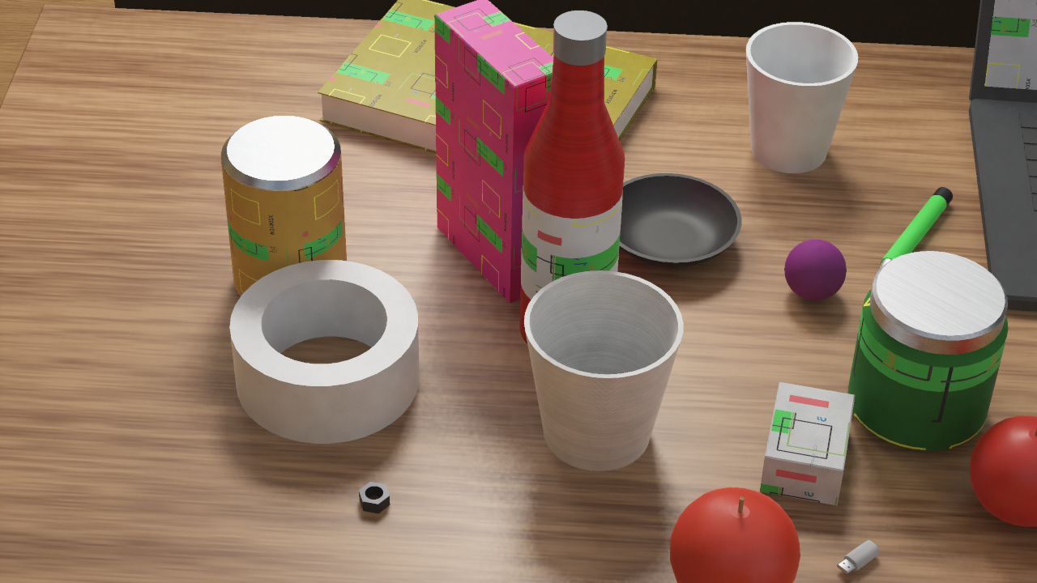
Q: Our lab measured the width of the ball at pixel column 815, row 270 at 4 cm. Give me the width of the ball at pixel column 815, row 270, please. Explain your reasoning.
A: Physical size = 4.0 cm (given)
So the width is 4.0 cm.
